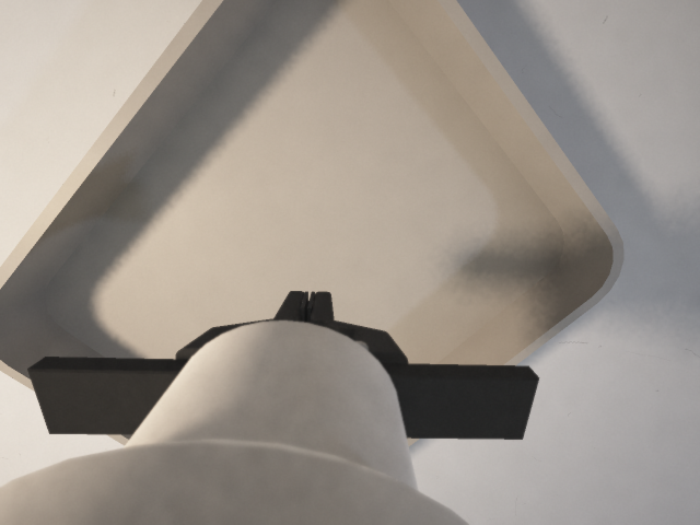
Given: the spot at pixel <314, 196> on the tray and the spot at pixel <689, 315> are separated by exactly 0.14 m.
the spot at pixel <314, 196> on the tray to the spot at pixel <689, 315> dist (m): 0.14
